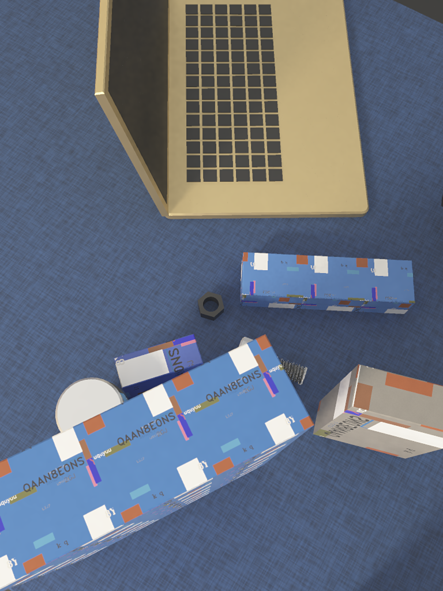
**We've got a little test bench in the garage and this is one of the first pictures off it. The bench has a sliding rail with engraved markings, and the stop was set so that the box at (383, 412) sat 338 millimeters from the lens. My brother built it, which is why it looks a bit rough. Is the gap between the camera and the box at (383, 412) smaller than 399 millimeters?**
Yep.

